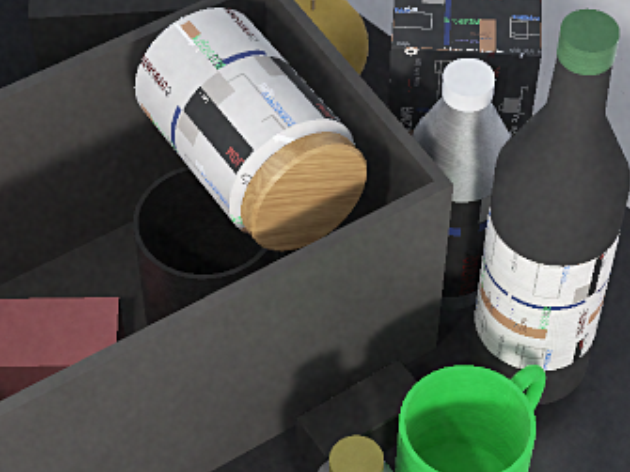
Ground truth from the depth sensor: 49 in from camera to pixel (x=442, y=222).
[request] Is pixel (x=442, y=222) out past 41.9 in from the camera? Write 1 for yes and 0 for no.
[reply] 1
